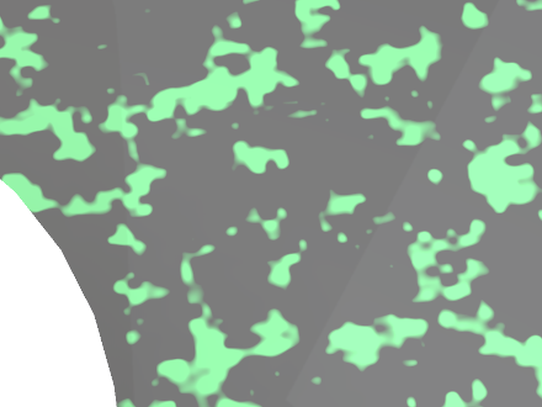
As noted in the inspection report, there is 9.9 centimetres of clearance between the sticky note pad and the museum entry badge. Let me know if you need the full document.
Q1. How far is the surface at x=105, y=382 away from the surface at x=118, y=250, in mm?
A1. Close to 66 mm.

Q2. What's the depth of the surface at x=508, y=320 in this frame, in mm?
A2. Around 343 mm.

